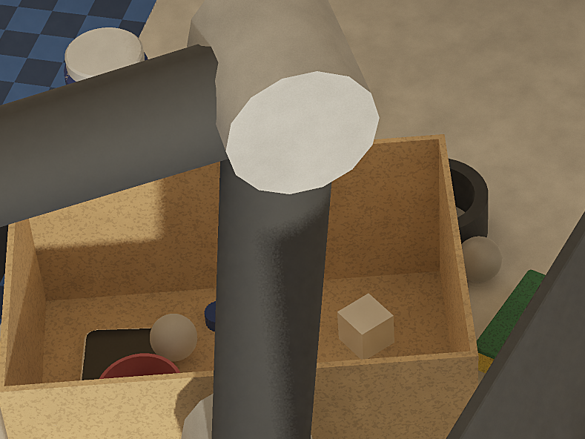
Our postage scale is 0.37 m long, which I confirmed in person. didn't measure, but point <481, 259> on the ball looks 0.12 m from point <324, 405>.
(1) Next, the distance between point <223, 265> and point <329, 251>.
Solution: 0.5 m
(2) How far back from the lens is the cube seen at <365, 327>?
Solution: 1.78 m
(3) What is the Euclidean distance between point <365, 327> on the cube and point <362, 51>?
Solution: 0.43 m
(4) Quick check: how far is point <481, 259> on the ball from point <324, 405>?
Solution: 0.29 m
